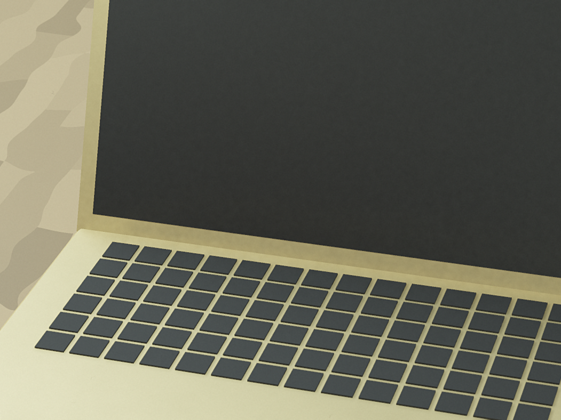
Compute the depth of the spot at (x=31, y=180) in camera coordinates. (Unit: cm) ~121.5 centimetres
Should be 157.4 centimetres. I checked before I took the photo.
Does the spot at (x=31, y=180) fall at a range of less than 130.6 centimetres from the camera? No
